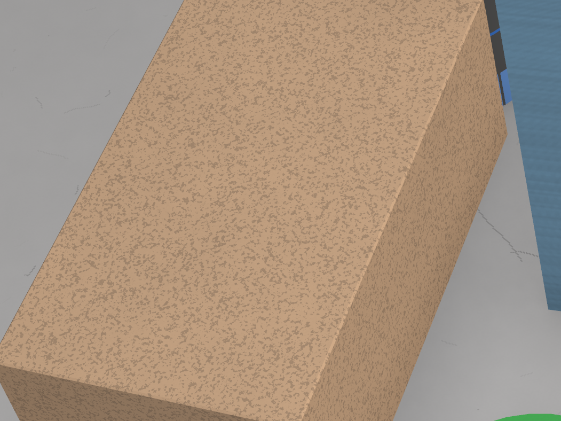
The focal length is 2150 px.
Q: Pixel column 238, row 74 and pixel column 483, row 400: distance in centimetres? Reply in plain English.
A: Estimated: 17cm.
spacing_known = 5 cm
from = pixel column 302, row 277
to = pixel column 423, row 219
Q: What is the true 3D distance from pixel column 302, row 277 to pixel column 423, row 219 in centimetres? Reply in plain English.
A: 5cm
